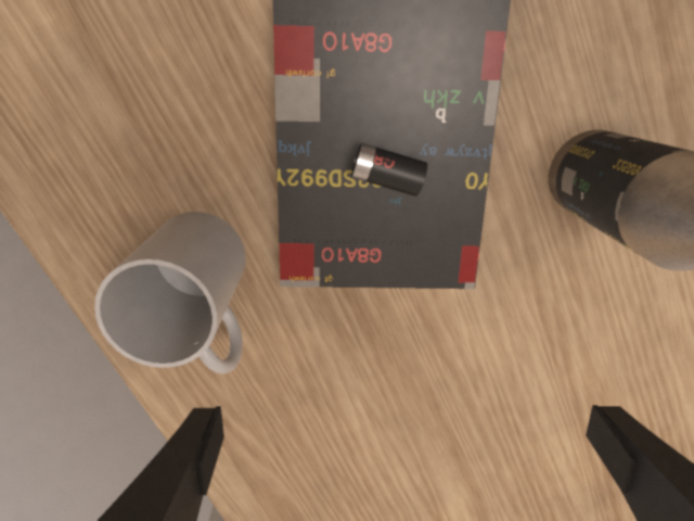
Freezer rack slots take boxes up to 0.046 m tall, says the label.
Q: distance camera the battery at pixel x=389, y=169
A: 0.355 m.
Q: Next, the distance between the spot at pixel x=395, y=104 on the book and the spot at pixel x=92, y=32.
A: 0.22 m.
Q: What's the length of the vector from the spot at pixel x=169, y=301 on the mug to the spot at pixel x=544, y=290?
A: 0.313 m.
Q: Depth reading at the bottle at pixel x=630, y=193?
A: 0.291 m.
